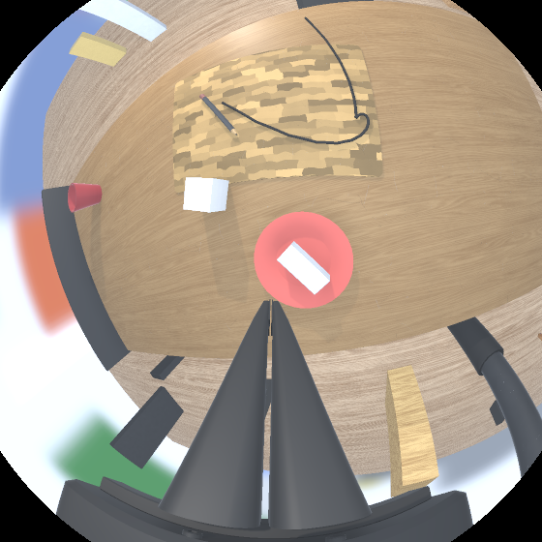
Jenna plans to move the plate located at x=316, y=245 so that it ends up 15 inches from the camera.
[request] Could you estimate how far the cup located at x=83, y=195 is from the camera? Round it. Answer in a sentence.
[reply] Relative to the camera, the cup located at x=83, y=195 sits at a depth of 13 inches.
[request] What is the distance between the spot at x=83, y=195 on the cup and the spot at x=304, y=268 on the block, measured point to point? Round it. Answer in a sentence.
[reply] Measured in 3D, the distance from the spot at x=83, y=195 on the cup to the spot at x=304, y=268 on the block is 22 inches.
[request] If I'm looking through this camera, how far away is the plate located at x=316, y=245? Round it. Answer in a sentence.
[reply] The range from the camera to the plate located at x=316, y=245 is 12 inches.
